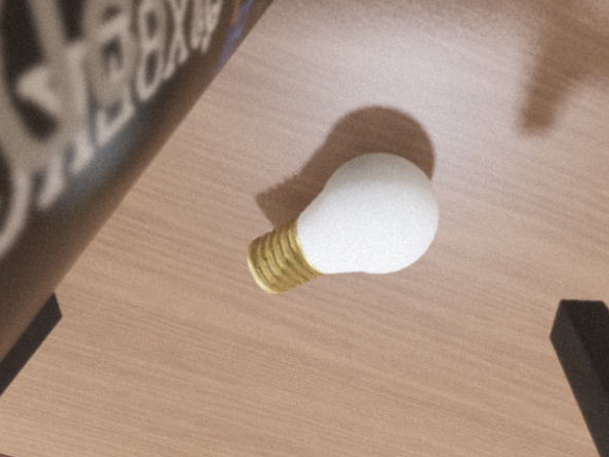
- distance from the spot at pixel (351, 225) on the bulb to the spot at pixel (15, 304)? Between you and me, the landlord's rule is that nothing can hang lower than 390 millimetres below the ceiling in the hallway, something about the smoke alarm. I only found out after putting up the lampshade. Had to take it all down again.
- 89 millimetres
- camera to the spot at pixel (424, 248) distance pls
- 123 millimetres
